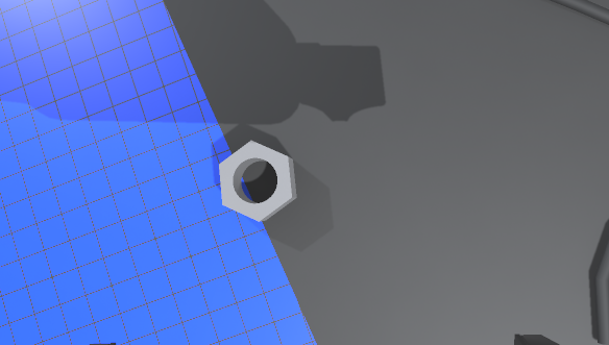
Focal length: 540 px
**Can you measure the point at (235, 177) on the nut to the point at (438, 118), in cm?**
9.9

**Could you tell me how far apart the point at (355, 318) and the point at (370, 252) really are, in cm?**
3.1

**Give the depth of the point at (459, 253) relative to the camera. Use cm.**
25

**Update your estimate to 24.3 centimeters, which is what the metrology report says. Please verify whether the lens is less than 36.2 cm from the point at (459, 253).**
Yep

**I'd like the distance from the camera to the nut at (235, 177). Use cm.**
24.3

